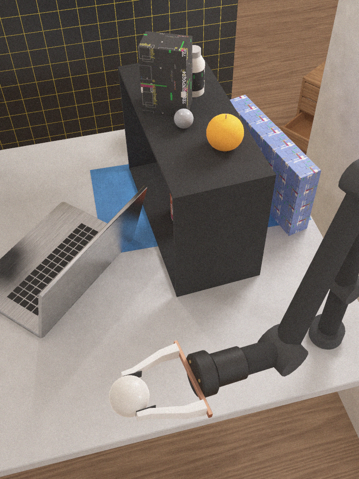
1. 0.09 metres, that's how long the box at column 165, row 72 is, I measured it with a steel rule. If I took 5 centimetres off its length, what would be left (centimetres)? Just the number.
4
